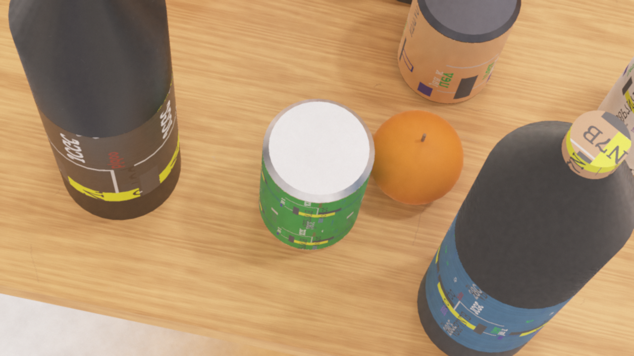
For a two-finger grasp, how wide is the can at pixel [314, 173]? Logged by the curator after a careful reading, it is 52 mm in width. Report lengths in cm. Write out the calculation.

Real size: about 5.2 cm (your figure)
Answer: 5.2 cm
